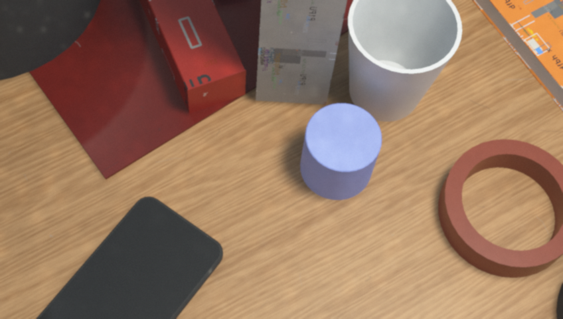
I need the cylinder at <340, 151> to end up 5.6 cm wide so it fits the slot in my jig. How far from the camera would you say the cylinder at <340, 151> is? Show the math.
Physical size ≈ 5.2 cm
Endpoints: (304, 139), (375, 163)
Apparent size = √((375 − 304)² + (163 − 139)²) = 75 px
Focal length ≈ 910 px
Distance = focal length × physical size ÷ apparent size = 910 × 5.2 ÷ 75 = 63.1 cm
